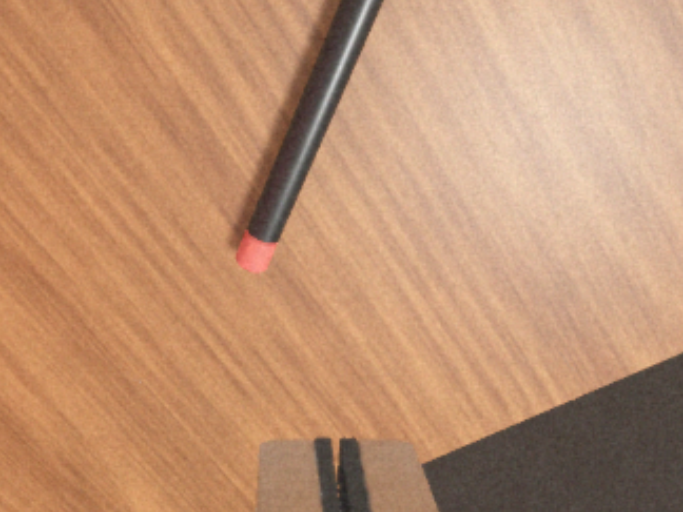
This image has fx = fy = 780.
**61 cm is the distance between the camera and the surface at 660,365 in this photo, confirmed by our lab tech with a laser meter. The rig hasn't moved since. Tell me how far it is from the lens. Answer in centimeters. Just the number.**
61

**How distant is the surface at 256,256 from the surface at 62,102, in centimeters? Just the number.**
6

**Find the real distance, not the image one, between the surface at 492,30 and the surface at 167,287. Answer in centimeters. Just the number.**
10.3

